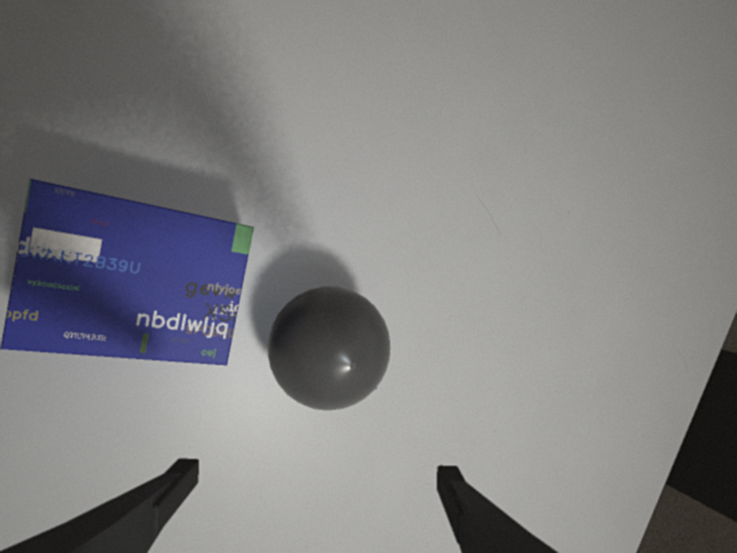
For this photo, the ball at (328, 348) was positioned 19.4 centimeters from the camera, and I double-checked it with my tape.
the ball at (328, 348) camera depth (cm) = 19.4
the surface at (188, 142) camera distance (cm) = 21.6
